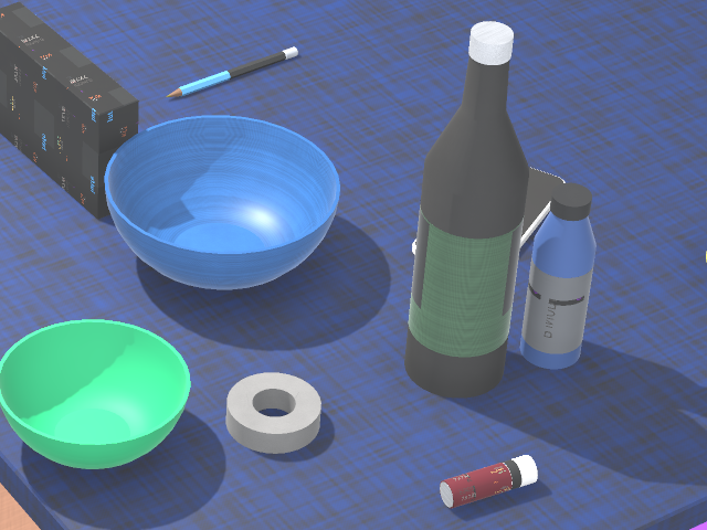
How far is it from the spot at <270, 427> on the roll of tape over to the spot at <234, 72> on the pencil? ~48 cm
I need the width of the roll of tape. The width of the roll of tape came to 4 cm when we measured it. 4 cm
